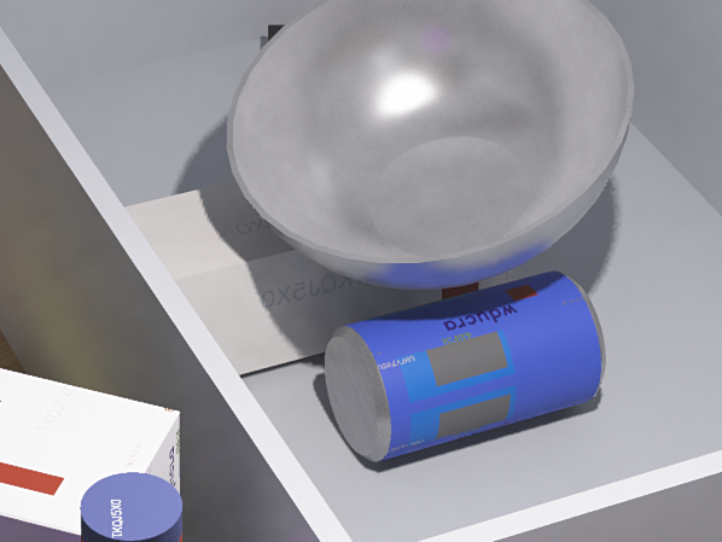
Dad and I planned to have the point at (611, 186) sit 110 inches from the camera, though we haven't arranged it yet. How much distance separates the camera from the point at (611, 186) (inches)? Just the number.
57.3
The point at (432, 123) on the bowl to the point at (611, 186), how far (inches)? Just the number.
6.6
